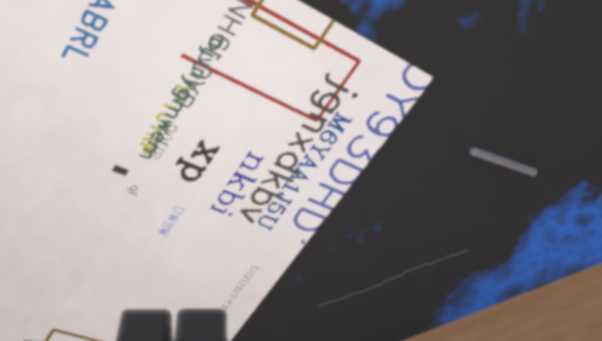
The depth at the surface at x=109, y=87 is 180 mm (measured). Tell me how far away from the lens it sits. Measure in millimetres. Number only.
180

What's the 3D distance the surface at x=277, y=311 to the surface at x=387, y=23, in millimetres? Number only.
99

